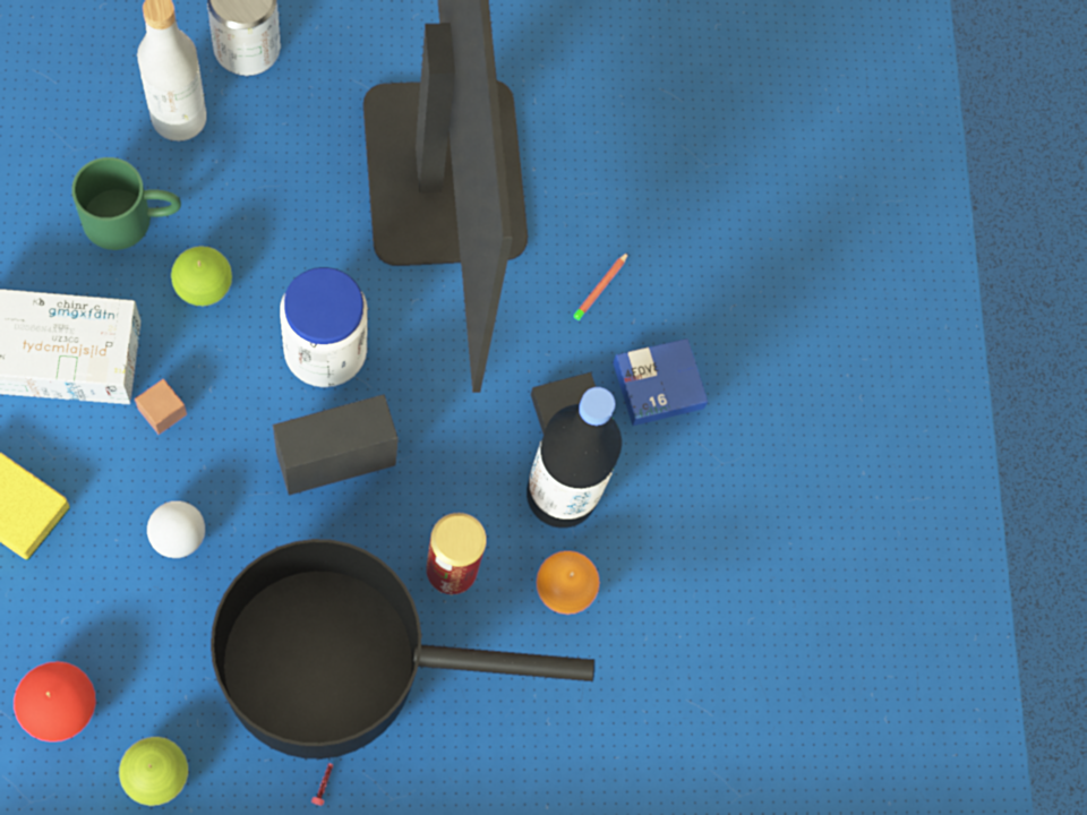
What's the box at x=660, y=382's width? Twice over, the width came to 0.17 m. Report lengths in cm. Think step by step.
Physical size ≈ 17.0 cm (your figure)
There's nothing to calculate: the width is 17.0 cm.
